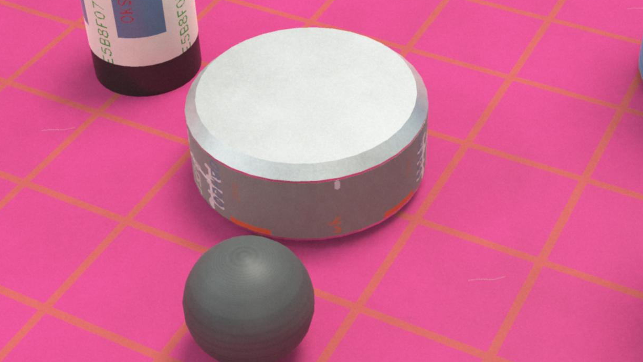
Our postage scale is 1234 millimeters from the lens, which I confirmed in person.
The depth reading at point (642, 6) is 491 millimeters.
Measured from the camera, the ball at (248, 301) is 325 millimeters away.
